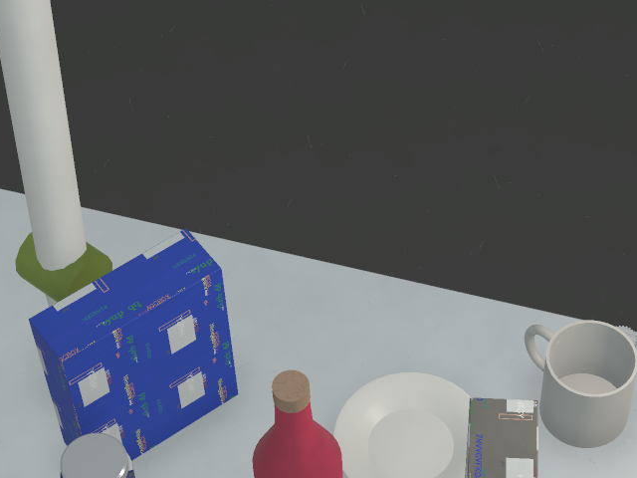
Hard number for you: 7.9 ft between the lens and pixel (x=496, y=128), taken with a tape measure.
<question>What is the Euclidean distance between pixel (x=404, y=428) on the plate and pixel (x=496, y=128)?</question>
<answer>3.5 ft.</answer>
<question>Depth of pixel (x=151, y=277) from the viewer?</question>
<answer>4.2 ft.</answer>
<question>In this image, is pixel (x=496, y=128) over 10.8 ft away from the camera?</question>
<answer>No.</answer>
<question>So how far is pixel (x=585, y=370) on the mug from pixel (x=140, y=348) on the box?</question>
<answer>1.2 ft.</answer>
